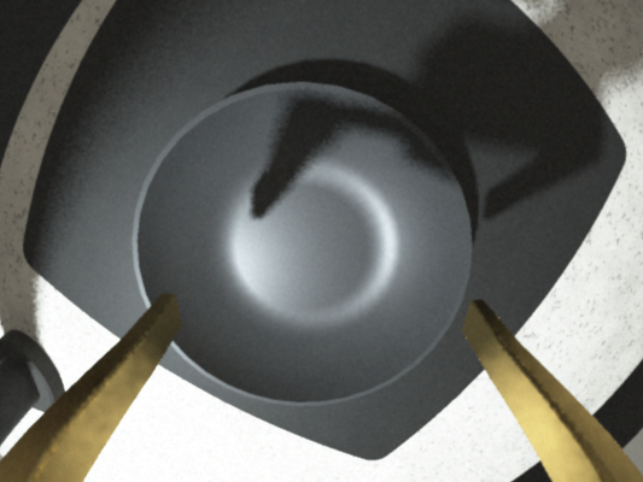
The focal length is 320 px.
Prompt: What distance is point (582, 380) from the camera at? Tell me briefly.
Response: The distance between the lens and point (582, 380) is 22.1 cm.

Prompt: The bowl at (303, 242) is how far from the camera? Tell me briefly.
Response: Relative to the camera, the bowl at (303, 242) sits at a depth of 16.9 cm.

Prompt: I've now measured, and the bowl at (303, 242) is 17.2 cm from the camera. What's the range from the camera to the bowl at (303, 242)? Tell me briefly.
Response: In camera coordinates, the bowl at (303, 242) has a depth of 17.2 cm.

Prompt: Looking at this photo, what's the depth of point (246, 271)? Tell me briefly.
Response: Relative to the camera, point (246, 271) sits at a depth of 17.6 cm.

